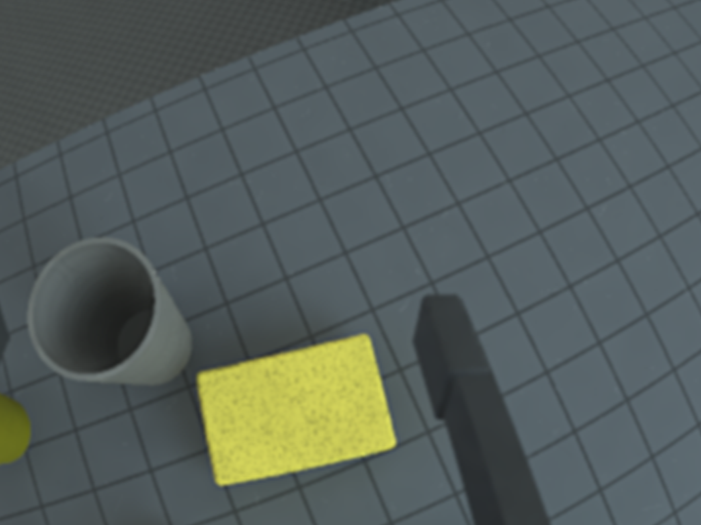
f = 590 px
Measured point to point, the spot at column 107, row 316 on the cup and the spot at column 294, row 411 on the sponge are 13 centimeters apart.
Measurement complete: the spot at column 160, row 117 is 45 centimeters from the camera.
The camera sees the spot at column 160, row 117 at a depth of 45 centimeters.
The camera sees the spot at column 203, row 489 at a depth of 36 centimeters.
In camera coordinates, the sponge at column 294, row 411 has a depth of 34 centimeters.
